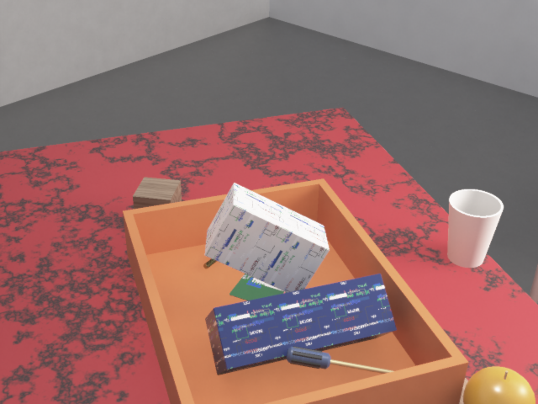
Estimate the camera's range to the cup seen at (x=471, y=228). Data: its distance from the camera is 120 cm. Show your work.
Depth = 120.0 cm (given)
So the depth is 120.0 cm.
